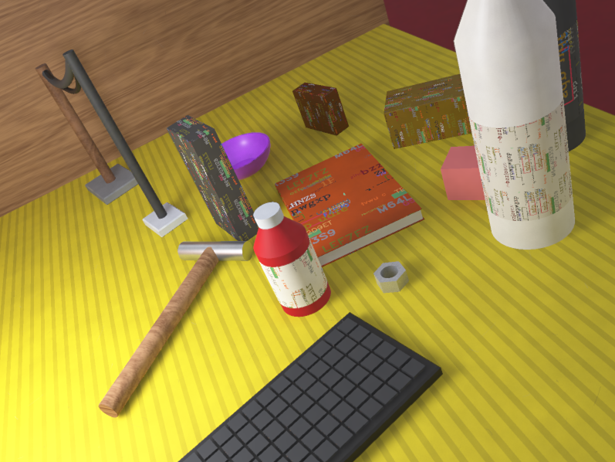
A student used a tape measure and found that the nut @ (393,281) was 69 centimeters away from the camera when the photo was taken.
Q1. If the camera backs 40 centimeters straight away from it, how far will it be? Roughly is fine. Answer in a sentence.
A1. That comes to 109 centimeters.

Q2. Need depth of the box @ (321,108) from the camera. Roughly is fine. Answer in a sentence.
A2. The depth is 101 centimeters.

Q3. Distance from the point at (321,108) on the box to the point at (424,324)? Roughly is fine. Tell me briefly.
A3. Straight line: 48 centimeters.

